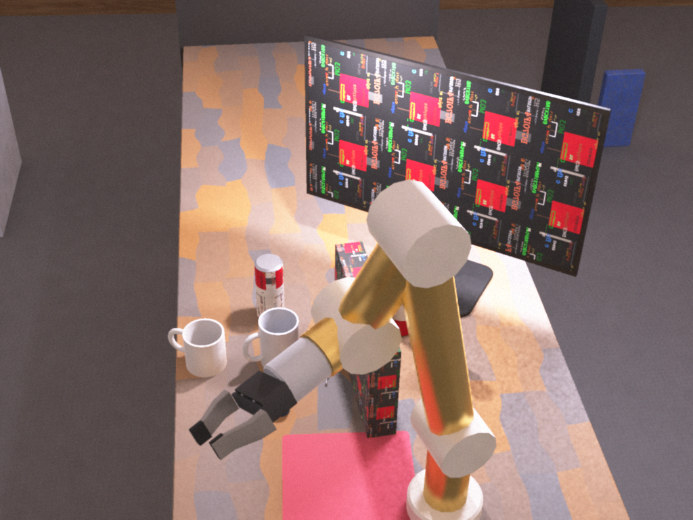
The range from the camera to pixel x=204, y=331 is 1.82 m.
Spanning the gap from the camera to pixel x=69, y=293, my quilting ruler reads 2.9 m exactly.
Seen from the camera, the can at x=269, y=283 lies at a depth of 1.69 m.
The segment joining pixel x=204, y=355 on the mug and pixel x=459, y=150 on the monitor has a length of 0.54 m.
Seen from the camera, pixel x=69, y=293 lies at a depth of 2.9 m.
